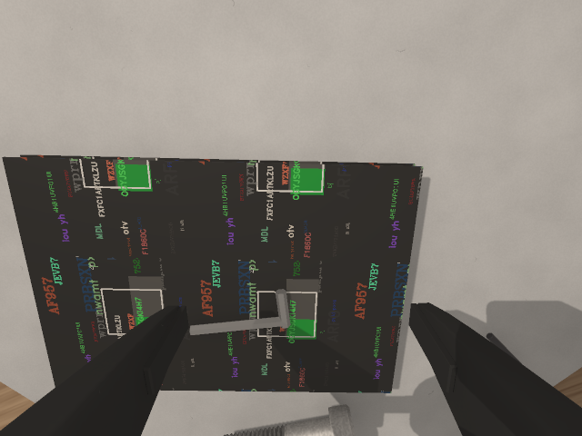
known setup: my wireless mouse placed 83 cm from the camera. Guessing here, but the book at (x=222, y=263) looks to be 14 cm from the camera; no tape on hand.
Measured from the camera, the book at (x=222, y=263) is 15.4 cm away.
